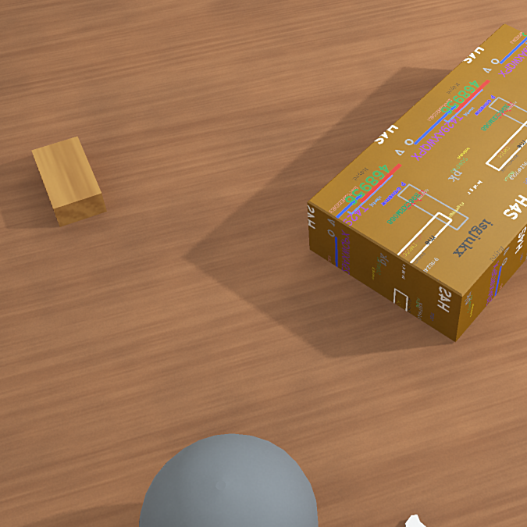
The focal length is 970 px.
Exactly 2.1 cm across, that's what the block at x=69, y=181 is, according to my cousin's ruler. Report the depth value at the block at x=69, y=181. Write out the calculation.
Real size ≈ 2.1 cm (your figure)
Opposite edges: (46, 189), (92, 171)
Apparent size = √((92 - 46)² + (189 - 171)²) = 49 px
Depth = focal length × real size / apparent size = 970 × 2.1 / 49 = 41.6 cm
